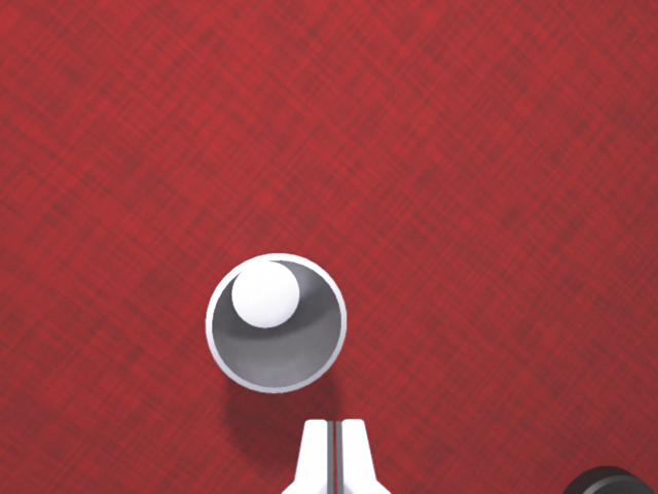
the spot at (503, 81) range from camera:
16 in
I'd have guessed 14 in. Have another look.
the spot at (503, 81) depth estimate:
16 in
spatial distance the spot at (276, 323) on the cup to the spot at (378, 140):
6 in
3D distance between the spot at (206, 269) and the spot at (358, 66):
7 in
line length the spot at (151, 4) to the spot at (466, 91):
9 in
